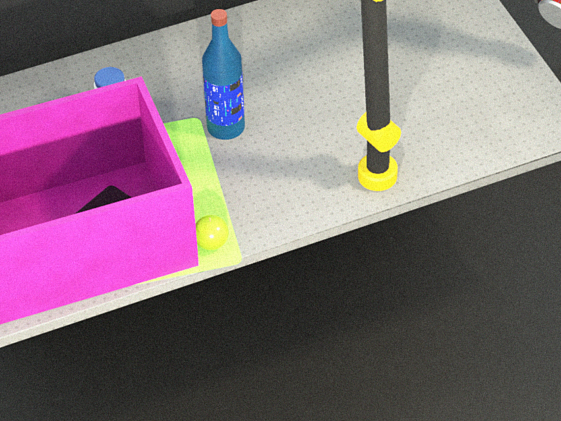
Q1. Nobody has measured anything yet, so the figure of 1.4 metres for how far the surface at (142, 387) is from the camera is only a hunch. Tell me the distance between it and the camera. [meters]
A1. Estimated at 4 metres.

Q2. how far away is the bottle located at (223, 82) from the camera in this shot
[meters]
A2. 3.5 metres.

